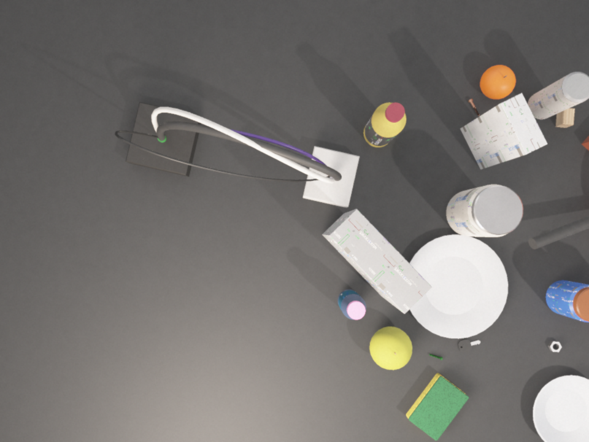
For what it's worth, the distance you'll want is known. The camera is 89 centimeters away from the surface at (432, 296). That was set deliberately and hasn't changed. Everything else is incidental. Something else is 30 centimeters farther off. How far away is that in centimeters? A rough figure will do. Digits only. 119
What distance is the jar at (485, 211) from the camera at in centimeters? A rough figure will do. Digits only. 76
